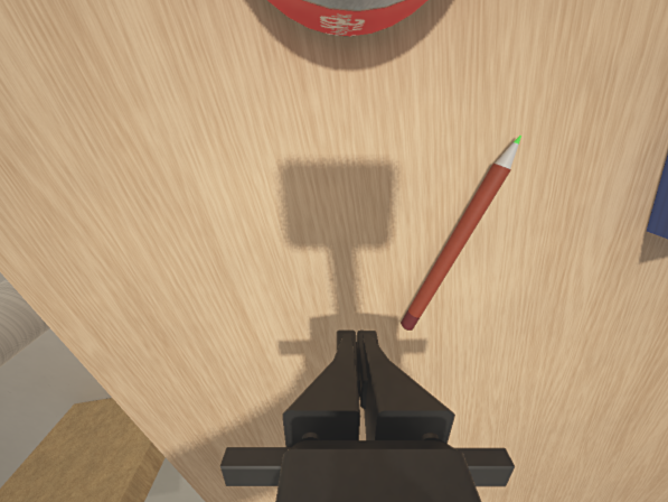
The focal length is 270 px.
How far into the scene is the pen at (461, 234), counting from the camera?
12.6 centimeters
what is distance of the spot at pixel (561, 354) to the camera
17.6 centimeters
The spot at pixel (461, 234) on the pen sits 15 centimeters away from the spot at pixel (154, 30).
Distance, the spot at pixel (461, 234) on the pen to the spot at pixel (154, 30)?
15 centimeters
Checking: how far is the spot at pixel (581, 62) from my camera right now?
10.2 centimeters
